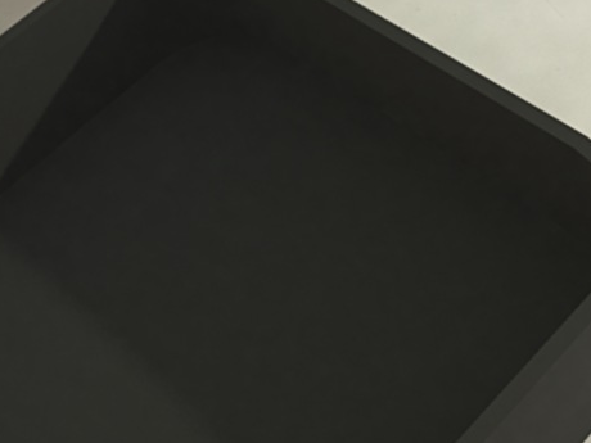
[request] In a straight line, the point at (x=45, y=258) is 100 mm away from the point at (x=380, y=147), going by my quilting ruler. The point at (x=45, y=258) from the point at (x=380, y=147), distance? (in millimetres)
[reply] 100 mm
